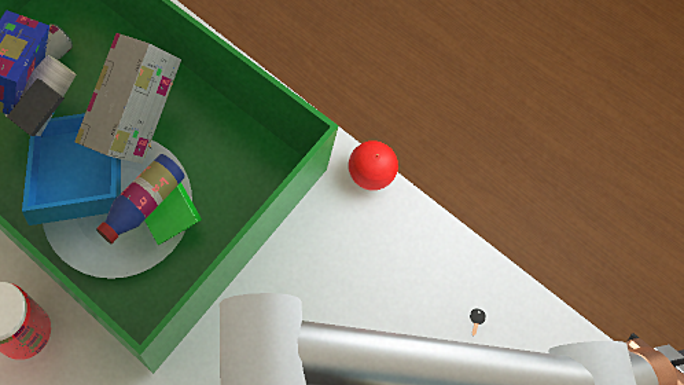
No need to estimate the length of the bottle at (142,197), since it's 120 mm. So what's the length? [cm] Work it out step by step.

Actual size ≈ 12.0 cm (as stated)
There's nothing to calculate: the length is 12.0 cm.
